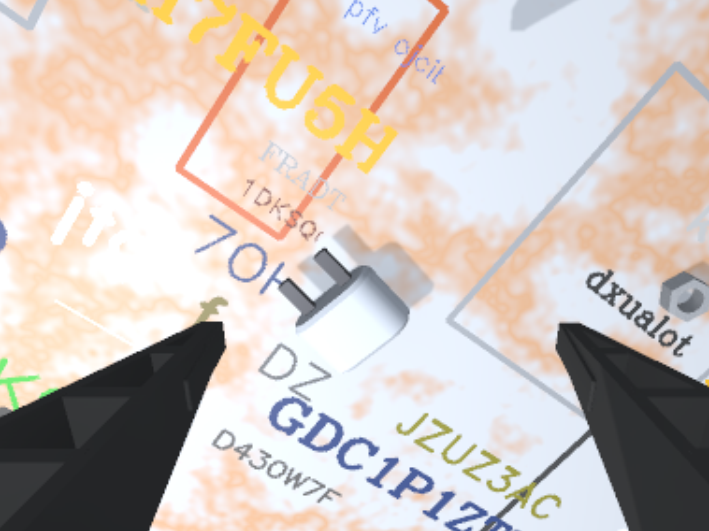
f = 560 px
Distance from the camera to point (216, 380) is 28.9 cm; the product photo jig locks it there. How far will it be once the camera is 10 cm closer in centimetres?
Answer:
18.9
